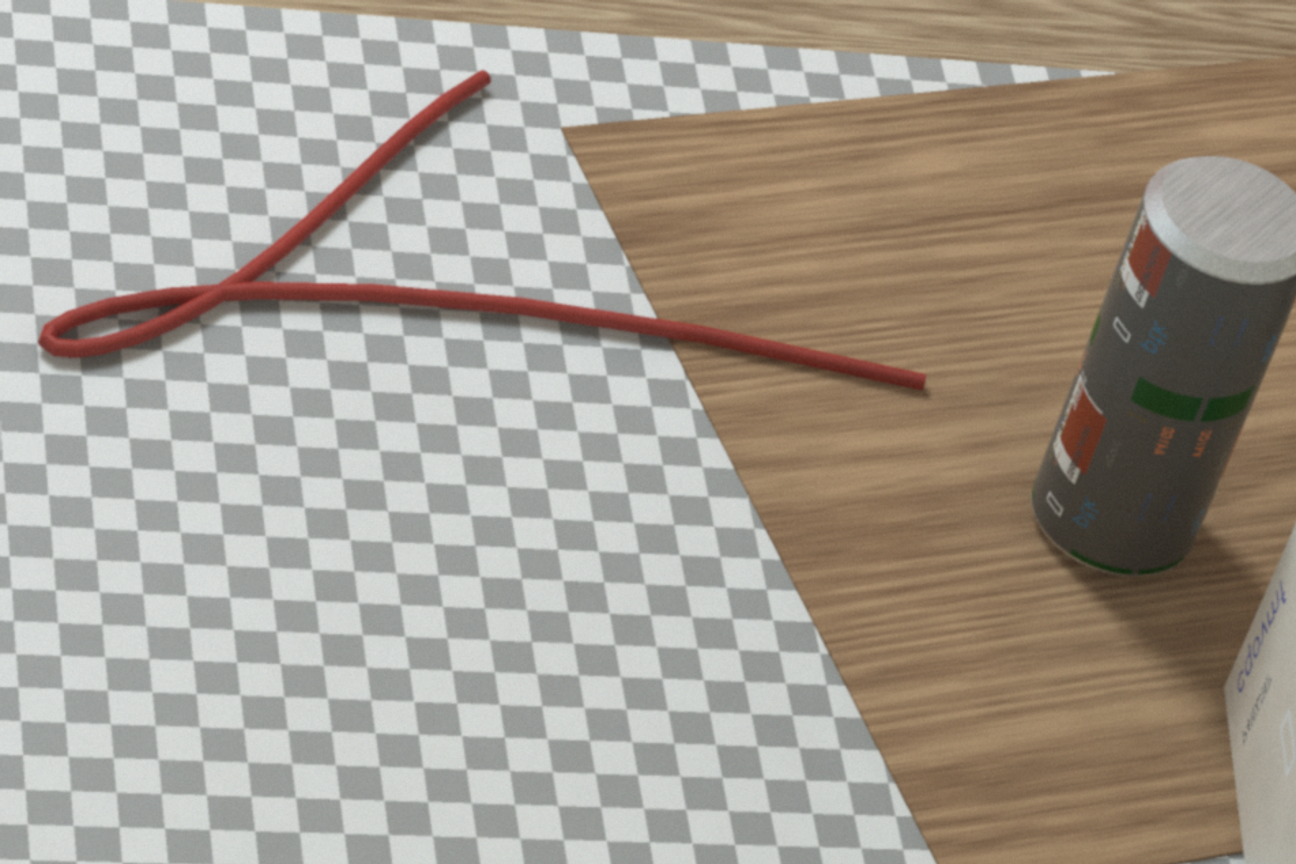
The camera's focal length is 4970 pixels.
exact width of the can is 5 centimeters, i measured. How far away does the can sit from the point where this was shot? In camera coordinates, the can has a depth of 140 centimeters.
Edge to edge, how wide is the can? In reality, the can is 5 centimeters wide.
